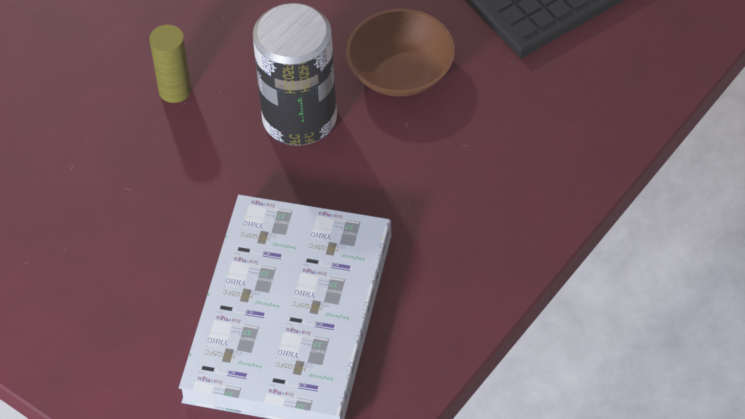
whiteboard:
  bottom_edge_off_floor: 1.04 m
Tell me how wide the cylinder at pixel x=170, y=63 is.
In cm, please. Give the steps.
Distance from the camera ≈ 192.3 cm
Edge pixels: (154, 66), (186, 61)
Size in pixels = sqrt((186 - 154)^2 + (66 - 61)^2) = 32 px
Focal length ≈ 2200 px
Real size = distance from the camera * size in pixels / focal length = 192.3 * 32 / 2200 = 2.8 cm
